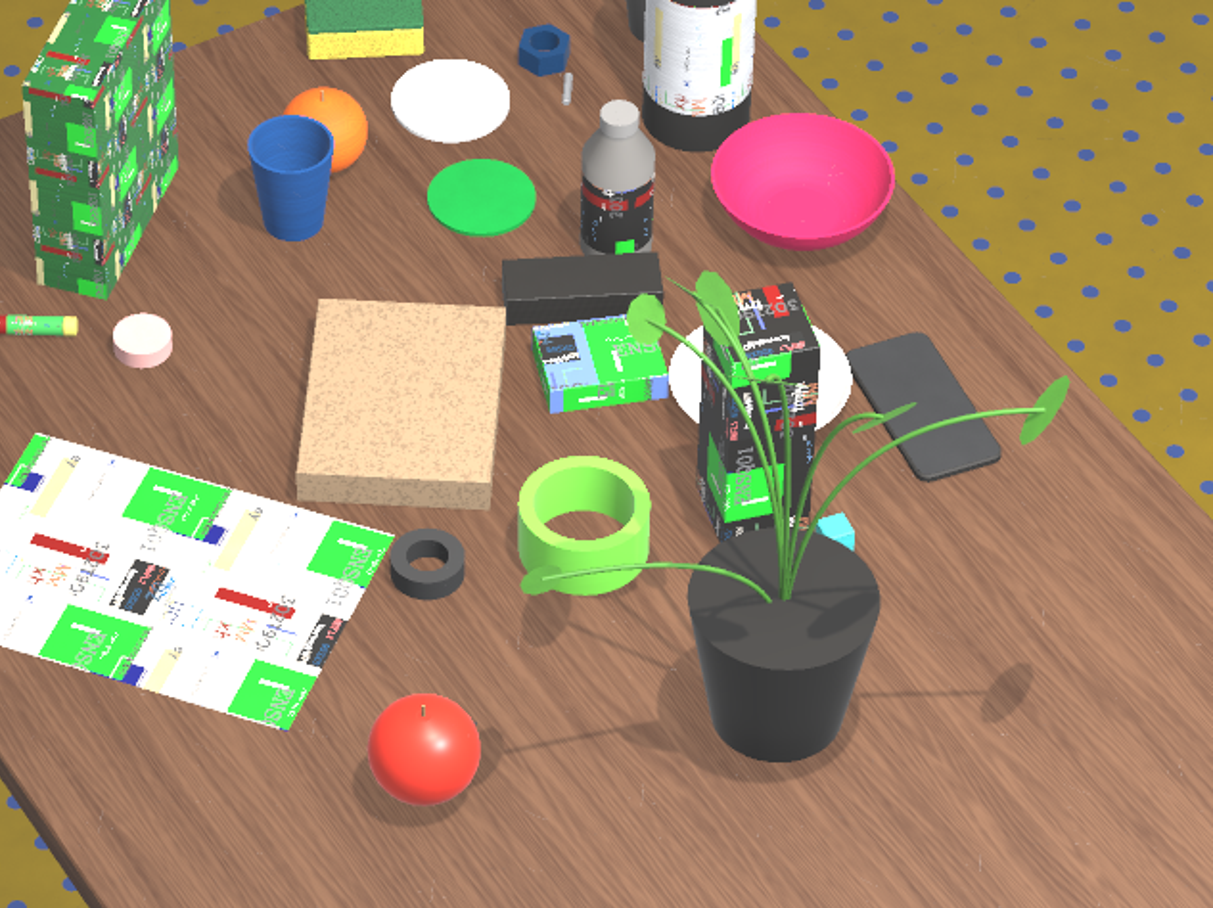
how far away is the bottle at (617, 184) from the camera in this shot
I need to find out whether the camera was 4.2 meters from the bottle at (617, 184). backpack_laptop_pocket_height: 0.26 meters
The bottle at (617, 184) sits about 4.13 meters away.
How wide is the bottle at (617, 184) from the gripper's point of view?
I'd put it at 0.06 meters.
